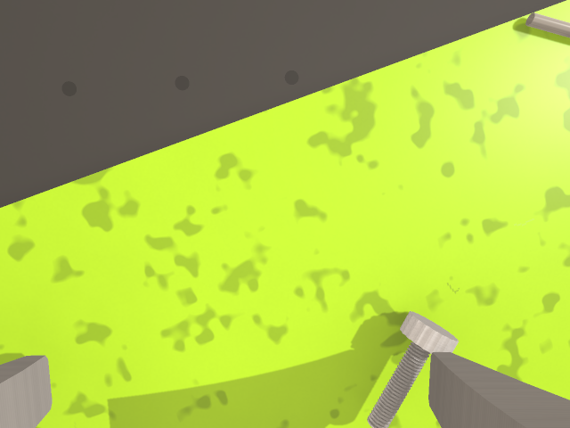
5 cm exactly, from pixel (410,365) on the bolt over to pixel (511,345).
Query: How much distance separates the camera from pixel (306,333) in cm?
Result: about 14 cm
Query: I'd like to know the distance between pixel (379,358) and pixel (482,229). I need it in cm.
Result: about 7 cm
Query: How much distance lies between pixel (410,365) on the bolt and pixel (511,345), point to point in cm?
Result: 5 cm
